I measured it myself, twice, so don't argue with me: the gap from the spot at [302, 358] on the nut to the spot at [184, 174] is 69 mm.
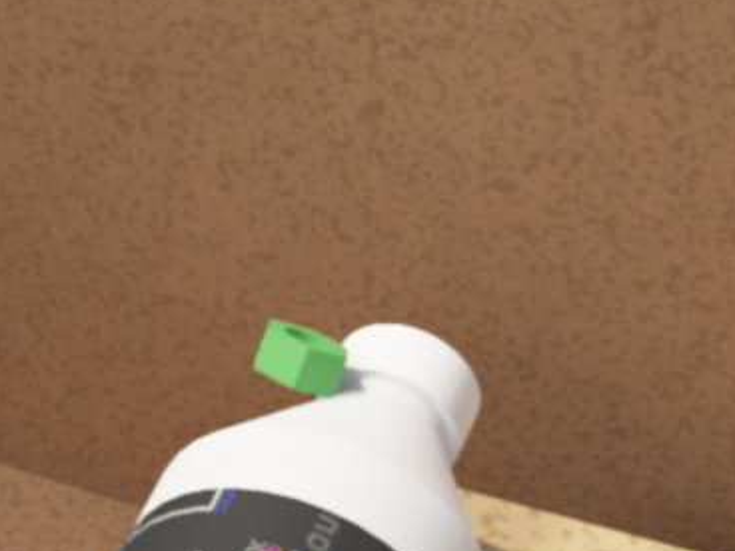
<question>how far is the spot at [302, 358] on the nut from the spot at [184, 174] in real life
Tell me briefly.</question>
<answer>Straight line: 69 mm.</answer>
